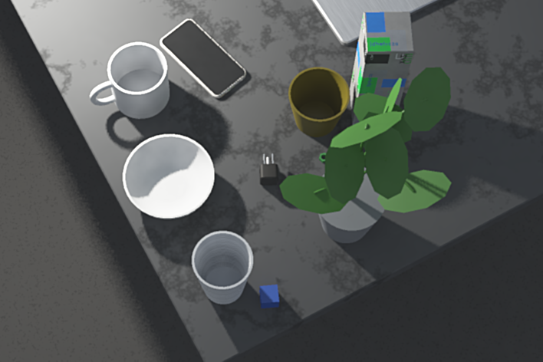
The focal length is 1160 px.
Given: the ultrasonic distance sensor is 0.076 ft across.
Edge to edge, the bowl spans 0.4 ft.
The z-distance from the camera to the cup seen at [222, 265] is 5.6 ft.
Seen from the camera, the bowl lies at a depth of 5.8 ft.
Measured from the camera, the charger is 5.7 ft away.
